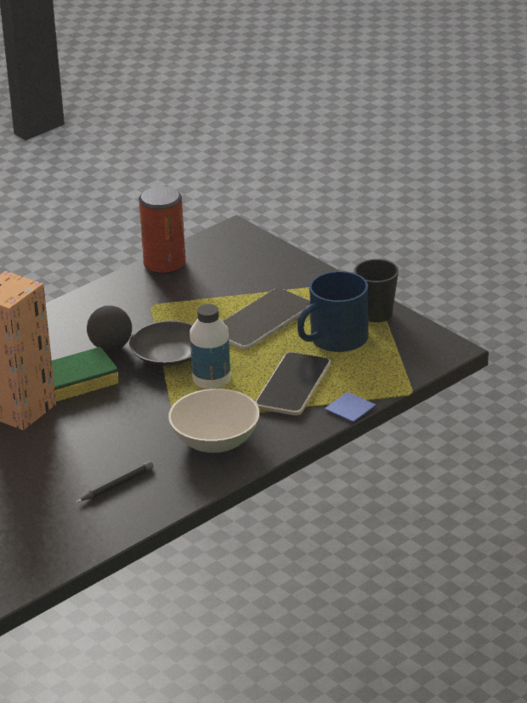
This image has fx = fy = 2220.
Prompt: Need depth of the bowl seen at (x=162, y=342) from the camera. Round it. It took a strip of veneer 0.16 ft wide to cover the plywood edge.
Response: Its depth is about 11 ft.

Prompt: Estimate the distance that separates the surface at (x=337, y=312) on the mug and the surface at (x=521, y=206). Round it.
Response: About 6 ft apart.

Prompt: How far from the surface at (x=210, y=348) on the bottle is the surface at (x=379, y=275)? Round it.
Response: It's about 1 ft.

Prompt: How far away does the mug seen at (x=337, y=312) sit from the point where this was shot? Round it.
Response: That's 10 ft.

